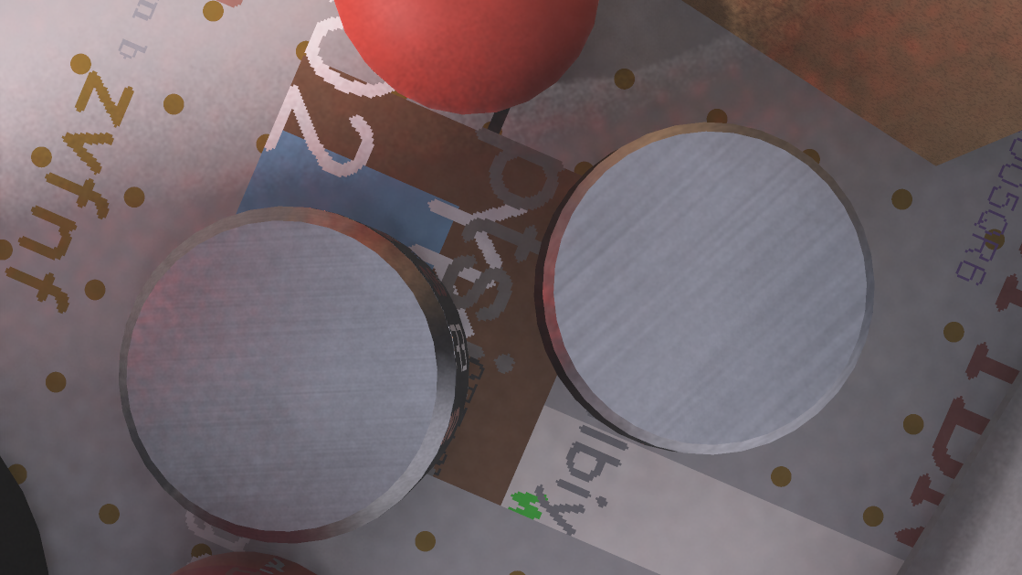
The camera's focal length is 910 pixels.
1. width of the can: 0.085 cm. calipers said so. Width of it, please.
Roughly 0.085m. The 0.085 cm figure must have the wrong number or unit.
